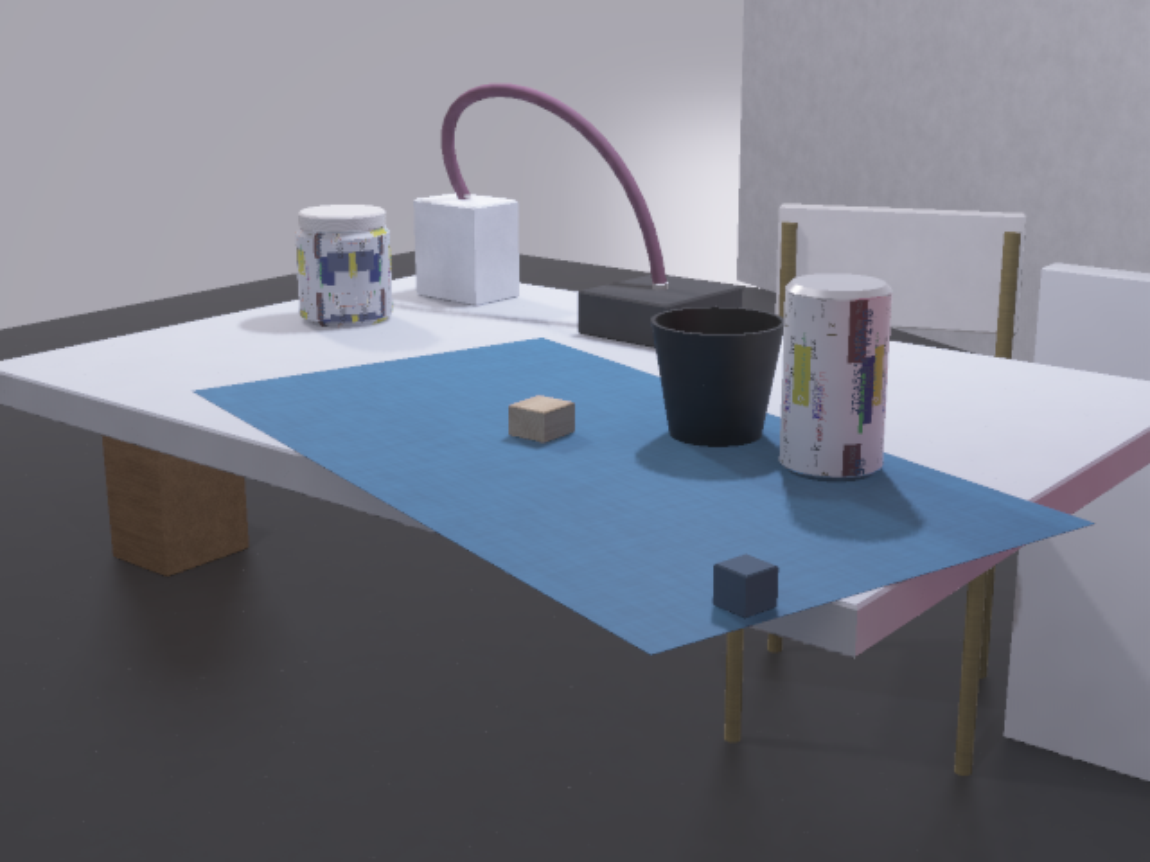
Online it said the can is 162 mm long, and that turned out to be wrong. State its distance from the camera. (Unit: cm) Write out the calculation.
Actual size: about 13.1 cm
Endpoints: (828, 481), (839, 273)
Size in pixels = sqrt((839 - 828)^2 + (481 - 273)^2) = 208 px
Focal length: about 1570 px
Distance = focal length * actual size / size in pixels = 1570 * 13.1 / 208 = 98.9 cm
